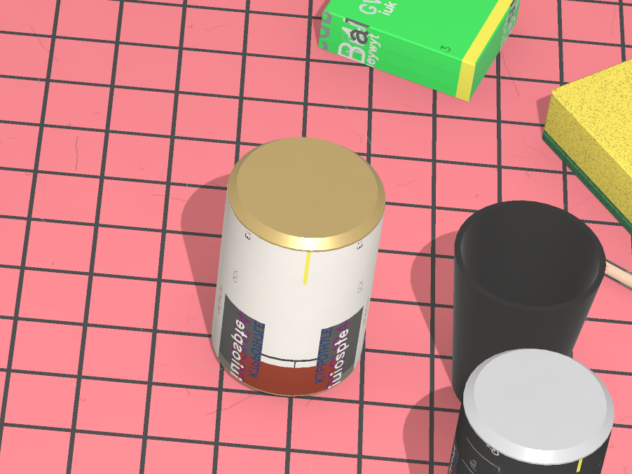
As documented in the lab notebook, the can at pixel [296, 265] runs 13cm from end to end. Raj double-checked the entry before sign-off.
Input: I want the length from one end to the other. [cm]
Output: 13
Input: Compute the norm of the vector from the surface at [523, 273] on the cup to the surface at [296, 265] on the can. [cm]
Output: 13
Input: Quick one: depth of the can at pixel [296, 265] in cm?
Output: 148
